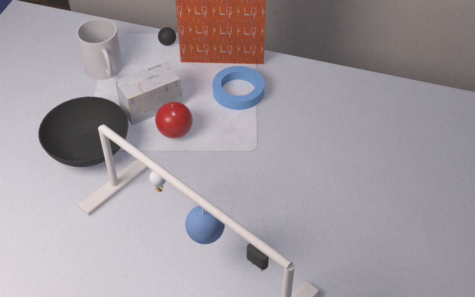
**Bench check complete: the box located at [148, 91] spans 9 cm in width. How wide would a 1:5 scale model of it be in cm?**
1.8 cm

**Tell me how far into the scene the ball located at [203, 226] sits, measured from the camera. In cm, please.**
114.1 cm

